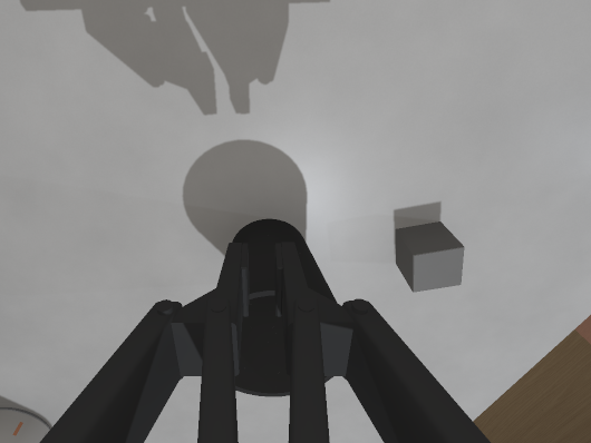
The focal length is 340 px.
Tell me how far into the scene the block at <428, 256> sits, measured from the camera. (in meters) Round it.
0.22 m
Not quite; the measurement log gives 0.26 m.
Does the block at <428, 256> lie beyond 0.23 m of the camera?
yes
